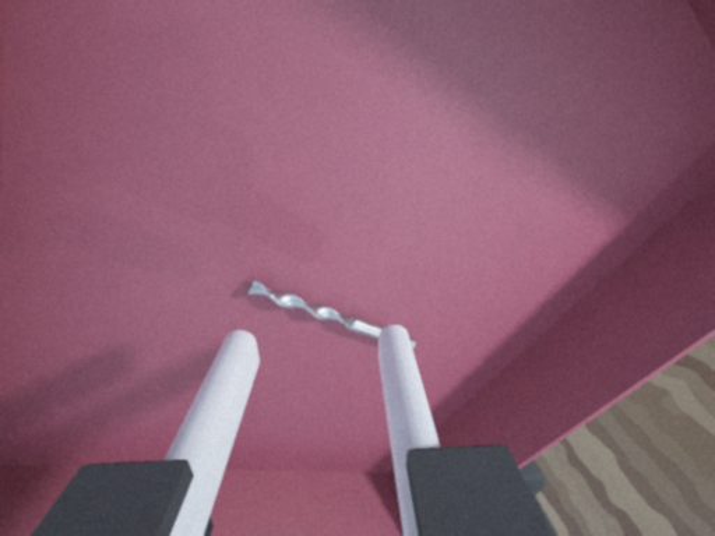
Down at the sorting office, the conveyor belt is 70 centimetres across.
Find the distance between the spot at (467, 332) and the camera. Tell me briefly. 17.8 centimetres or so.
